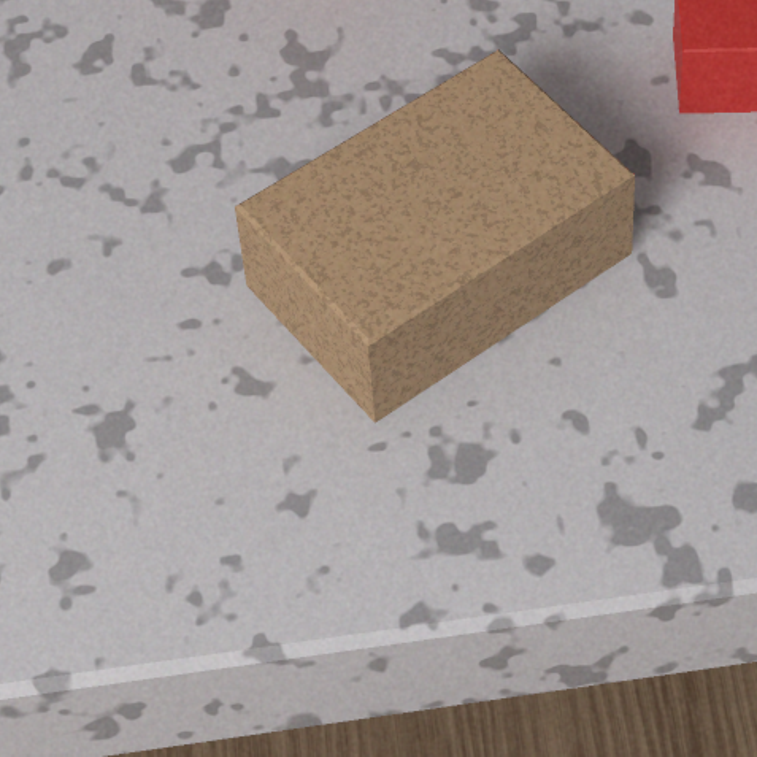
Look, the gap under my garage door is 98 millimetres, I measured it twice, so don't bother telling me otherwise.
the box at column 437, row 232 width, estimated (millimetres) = 48
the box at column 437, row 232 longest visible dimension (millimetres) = 69
